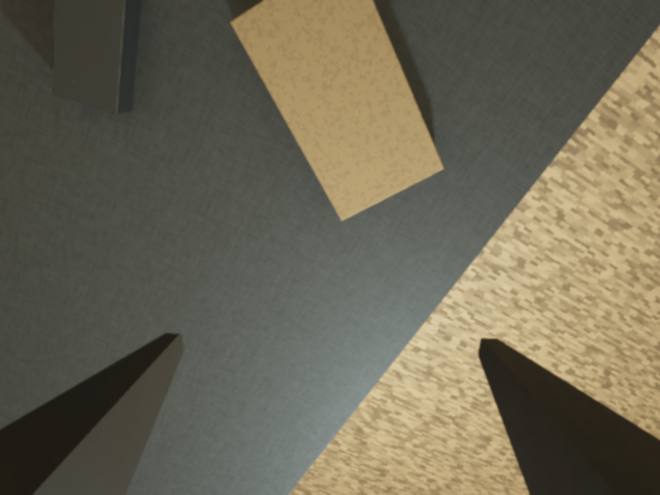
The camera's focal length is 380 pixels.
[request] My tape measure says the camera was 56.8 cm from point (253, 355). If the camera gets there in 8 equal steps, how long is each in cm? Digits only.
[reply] 7.1
